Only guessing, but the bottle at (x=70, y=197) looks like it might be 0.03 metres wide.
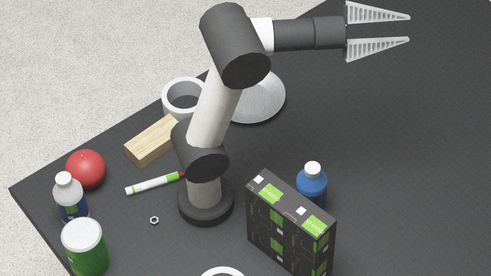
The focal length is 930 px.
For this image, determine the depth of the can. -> approximately 1.66 metres
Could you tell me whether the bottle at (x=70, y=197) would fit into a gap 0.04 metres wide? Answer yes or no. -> no
